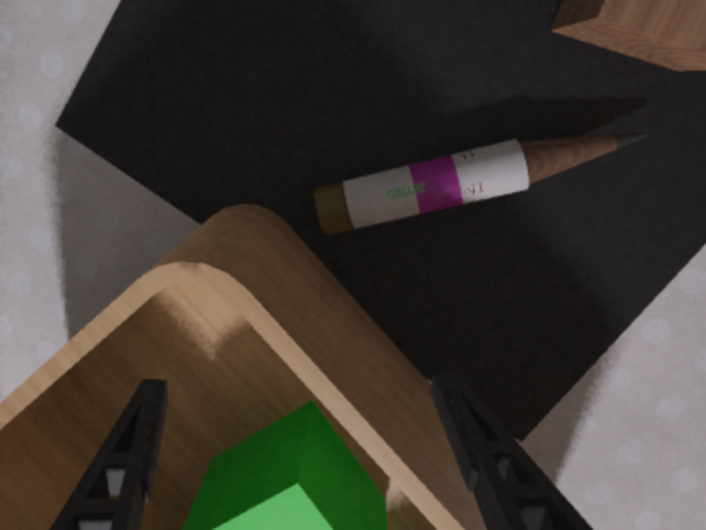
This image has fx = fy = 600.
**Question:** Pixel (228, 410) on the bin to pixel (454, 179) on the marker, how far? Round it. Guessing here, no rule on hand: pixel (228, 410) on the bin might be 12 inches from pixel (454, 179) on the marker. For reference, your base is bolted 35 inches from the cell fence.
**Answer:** approx. 5 inches

